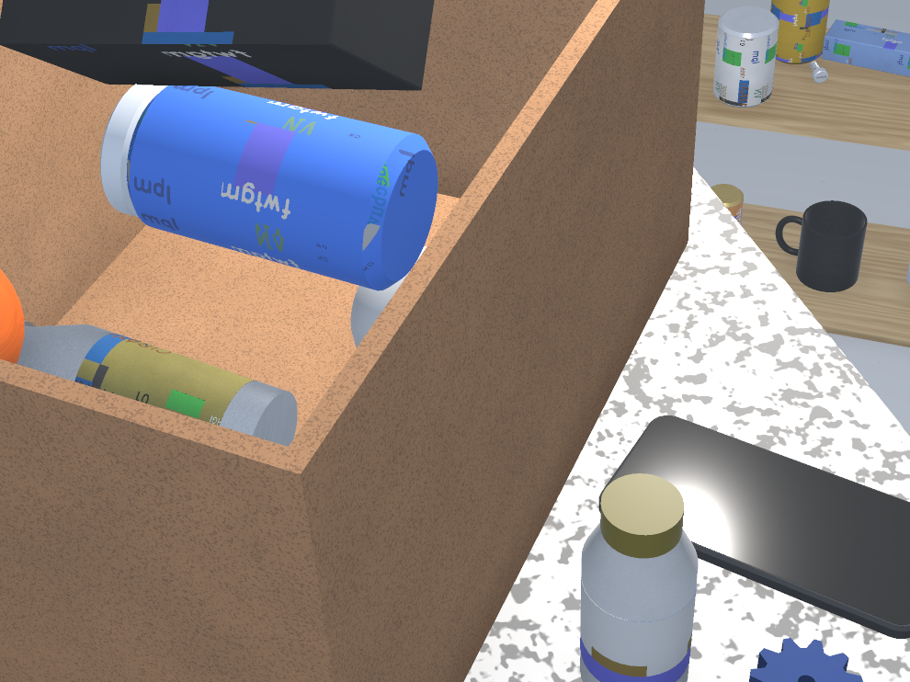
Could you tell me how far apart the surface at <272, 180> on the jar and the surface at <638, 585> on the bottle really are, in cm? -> 24.1 centimeters.
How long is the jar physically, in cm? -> 15.8 centimeters.
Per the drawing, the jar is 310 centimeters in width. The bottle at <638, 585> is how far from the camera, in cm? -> 56.3 centimeters.
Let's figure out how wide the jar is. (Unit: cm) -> About 7.1 centimeters, going by the photo. Is 310 centimeters a typo?
